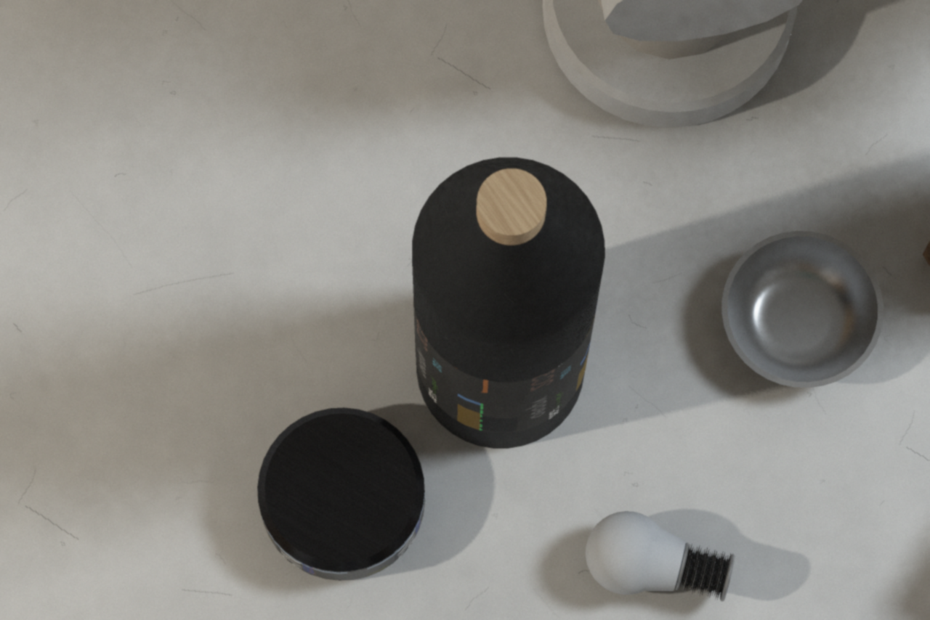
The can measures 0.08m across.
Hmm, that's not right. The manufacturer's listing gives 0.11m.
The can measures 0.11m across.
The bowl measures 0.11m across.
